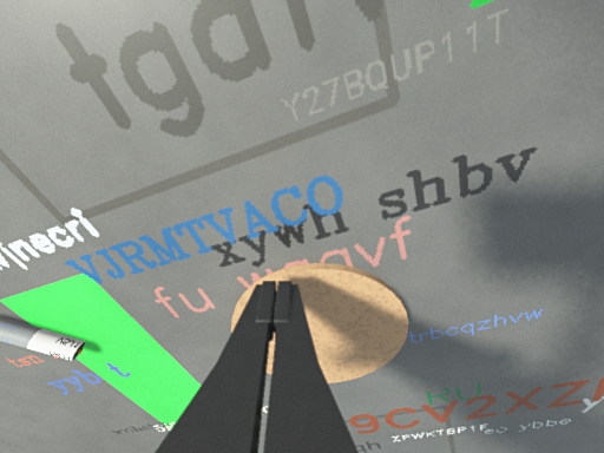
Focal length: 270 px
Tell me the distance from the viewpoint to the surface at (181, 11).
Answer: 7.6 centimetres
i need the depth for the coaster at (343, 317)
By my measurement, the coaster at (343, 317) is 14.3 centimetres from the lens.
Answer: 14.3 centimetres
